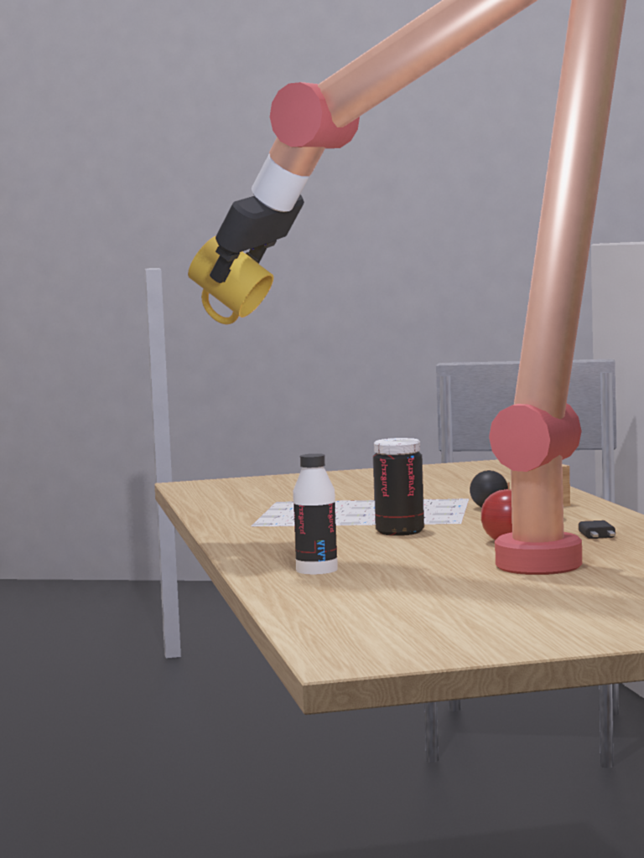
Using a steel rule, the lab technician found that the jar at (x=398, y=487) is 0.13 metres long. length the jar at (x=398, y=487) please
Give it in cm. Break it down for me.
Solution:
True size: about 13.0 cm (from the question)
So the length is 13.0 cm.
